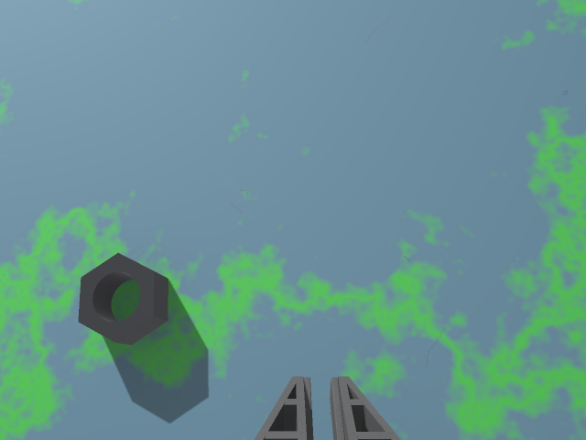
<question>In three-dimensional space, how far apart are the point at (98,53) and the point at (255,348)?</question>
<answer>Approximately 13.8 centimetres.</answer>
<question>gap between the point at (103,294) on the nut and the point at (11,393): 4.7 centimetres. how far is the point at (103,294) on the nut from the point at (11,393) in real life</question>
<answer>4.7 centimetres, going by the figure you gave.</answer>
